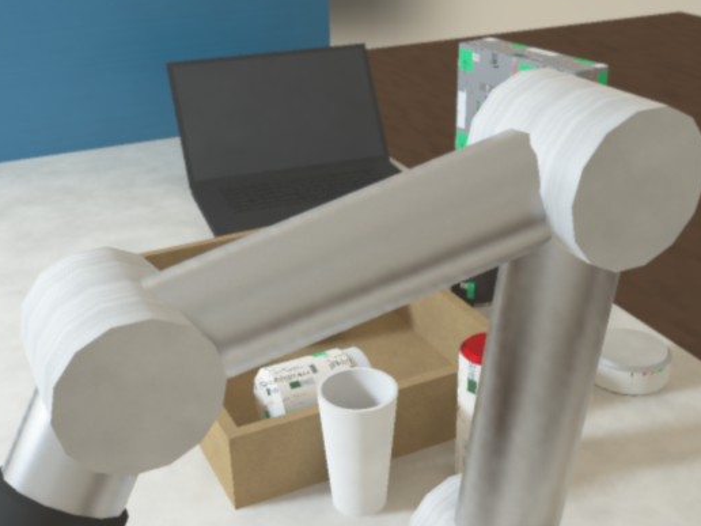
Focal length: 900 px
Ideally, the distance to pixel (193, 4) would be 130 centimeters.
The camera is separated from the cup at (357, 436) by 71.3 centimeters.
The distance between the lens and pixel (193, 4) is 165.3 centimeters.
